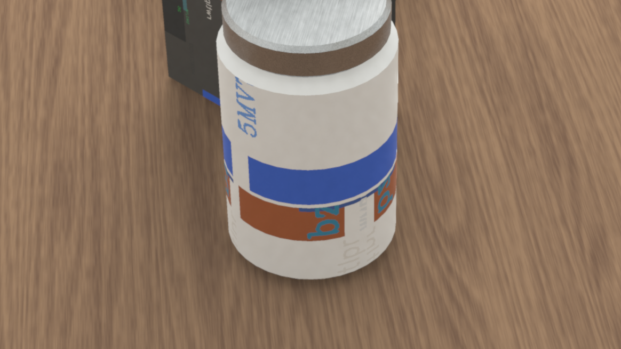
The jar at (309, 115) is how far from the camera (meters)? 0.7 metres
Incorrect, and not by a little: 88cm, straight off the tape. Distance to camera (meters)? 0.88 metres
